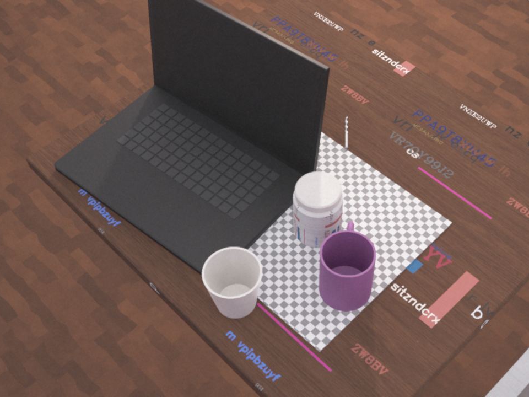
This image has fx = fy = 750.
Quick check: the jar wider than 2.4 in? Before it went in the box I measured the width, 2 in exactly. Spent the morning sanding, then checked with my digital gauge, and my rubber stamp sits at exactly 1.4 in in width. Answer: No.
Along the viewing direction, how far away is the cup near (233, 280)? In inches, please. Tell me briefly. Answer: It's 30.9 in away.
